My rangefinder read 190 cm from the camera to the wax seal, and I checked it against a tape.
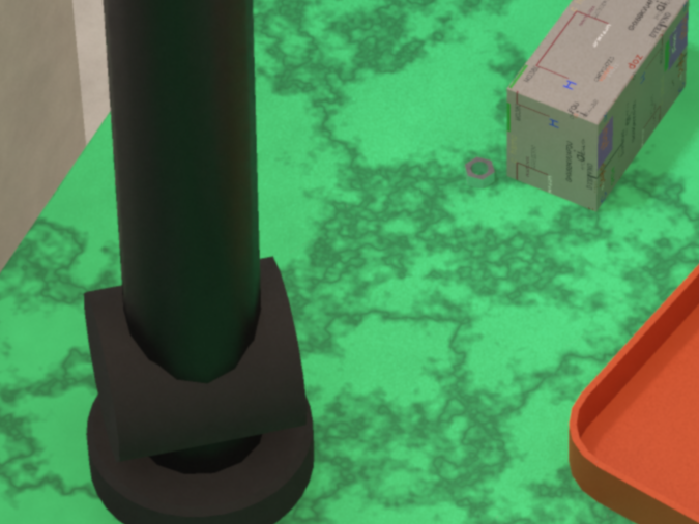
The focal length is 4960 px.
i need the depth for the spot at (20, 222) 349 cm
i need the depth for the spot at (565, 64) 288 cm
